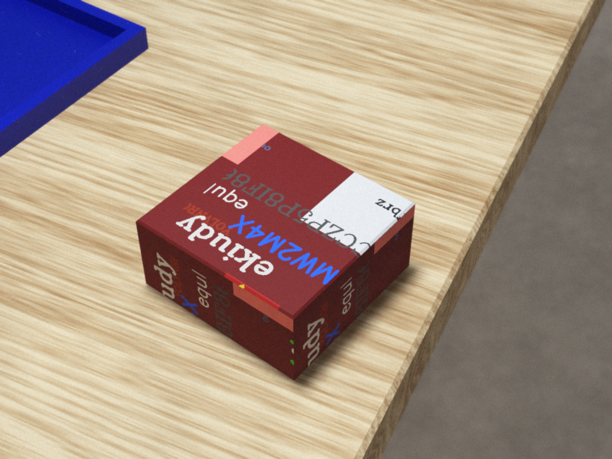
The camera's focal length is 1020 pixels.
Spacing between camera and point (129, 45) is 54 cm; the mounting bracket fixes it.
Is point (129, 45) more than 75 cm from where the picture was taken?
no
